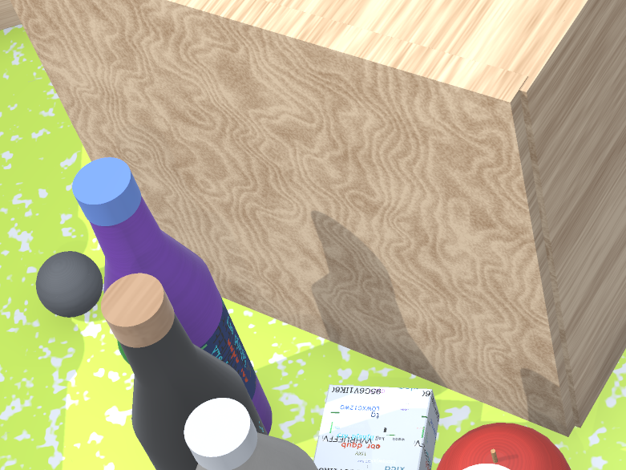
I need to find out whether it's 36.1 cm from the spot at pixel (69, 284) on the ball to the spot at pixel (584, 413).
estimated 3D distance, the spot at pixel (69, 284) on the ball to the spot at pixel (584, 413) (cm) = 33.3
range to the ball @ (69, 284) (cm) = 98.2
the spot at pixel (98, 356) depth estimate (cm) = 98.9
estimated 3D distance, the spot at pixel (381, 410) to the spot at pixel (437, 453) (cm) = 4.3
